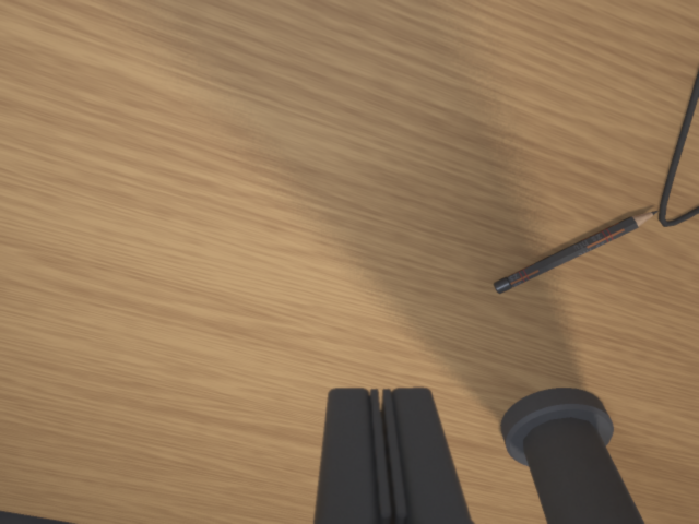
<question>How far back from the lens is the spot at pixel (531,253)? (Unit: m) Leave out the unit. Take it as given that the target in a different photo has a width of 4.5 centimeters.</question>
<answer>0.316</answer>
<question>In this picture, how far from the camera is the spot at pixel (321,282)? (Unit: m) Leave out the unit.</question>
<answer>0.331</answer>
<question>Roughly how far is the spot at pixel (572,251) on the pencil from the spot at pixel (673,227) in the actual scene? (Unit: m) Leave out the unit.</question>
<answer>0.067</answer>
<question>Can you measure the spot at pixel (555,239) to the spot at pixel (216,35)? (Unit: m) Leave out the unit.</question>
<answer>0.24</answer>
